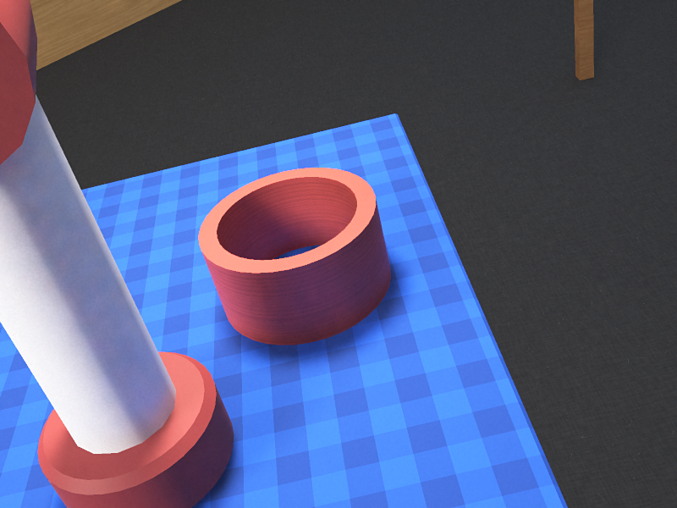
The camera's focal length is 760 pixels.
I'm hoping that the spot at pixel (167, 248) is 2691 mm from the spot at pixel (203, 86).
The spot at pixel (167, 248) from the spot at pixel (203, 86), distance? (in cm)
Measured point to point, the spot at pixel (167, 248) and the spot at pixel (203, 86) are 241.1 centimetres apart.

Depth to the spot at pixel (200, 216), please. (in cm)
The spot at pixel (200, 216) is at a depth of 51.3 centimetres.

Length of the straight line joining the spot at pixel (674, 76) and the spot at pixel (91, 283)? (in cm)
Straight-line distance, the spot at pixel (674, 76) to the spot at pixel (91, 283): 218.1 centimetres.

